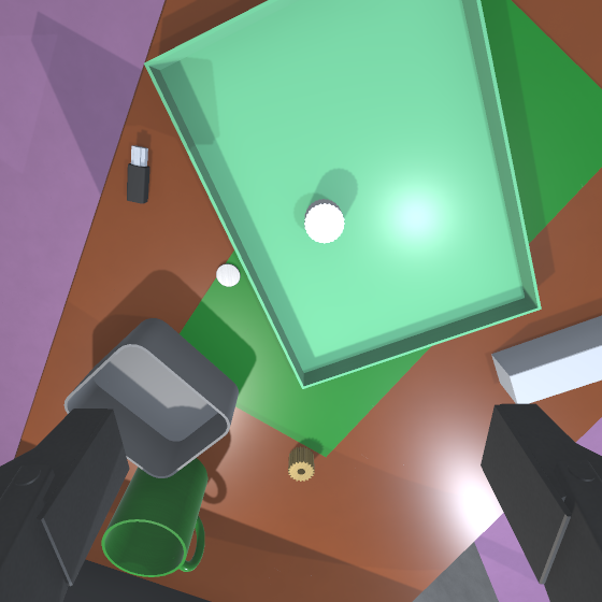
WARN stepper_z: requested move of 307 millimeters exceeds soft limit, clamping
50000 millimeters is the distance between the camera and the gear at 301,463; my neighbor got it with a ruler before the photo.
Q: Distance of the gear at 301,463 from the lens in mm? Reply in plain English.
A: Roughly 455 millimeters. The 50000 millimeters figure must have the wrong number or unit.
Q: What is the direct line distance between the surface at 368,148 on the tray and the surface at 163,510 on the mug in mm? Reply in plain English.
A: I get 399 millimeters.
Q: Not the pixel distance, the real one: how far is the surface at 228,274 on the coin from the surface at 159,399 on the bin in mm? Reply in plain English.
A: Roughly 170 millimeters in a straight line.
